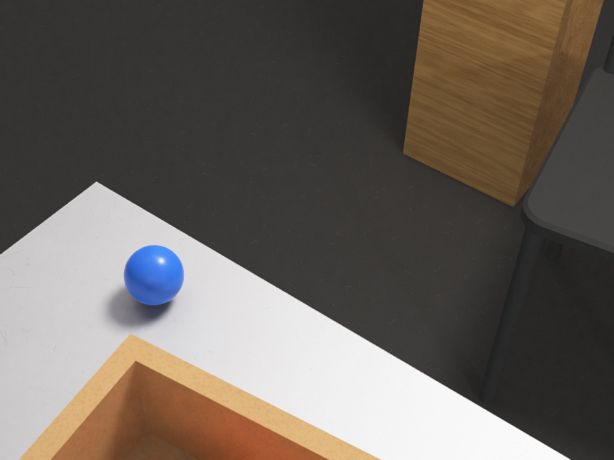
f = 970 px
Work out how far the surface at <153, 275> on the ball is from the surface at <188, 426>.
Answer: 11.7cm
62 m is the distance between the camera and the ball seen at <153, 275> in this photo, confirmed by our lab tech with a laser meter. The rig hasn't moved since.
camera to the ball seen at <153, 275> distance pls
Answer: Roughly 62.4cm. The 62 m figure must have the wrong number or unit.
